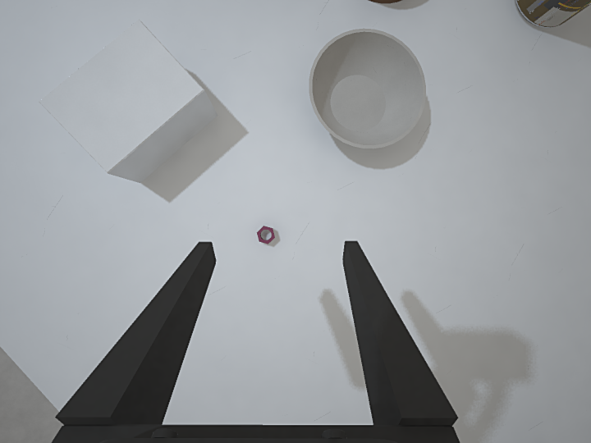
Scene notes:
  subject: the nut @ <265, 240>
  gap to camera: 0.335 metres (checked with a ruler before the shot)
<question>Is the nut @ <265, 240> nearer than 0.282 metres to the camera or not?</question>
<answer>no</answer>
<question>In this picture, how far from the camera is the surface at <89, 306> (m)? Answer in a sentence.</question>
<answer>The distance between the lens and the surface at <89, 306> is 0.328 metres.</answer>
